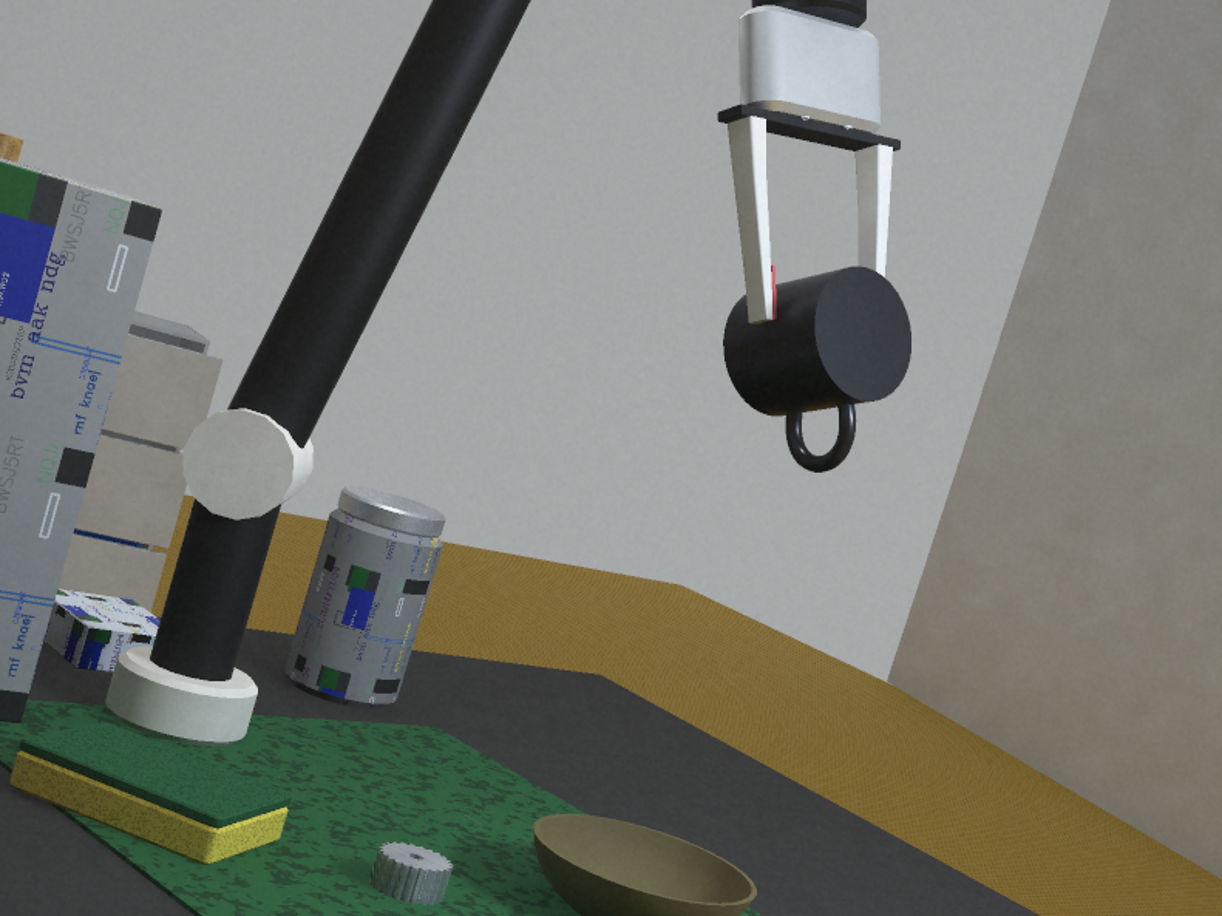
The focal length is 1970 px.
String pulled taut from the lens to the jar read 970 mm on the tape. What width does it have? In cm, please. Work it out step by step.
Depth = 97.0 cm (your figure)
Opposite edges: (309, 582), (420, 615)
Apparent size = sqrt((420 - 309)^2 + (615 - 582)^2) = 116 px
Actual size = depth * apparent size / focal length = 97.0 * 116 / 1970 = 5.7 cm
